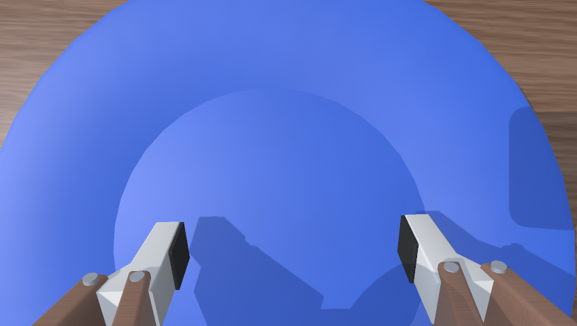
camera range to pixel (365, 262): 178 mm
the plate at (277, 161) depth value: 184 mm
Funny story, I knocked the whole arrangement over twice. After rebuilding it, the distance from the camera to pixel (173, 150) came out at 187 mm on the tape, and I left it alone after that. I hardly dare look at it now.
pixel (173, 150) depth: 187 mm
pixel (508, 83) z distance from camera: 166 mm
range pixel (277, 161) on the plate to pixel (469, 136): 83 mm
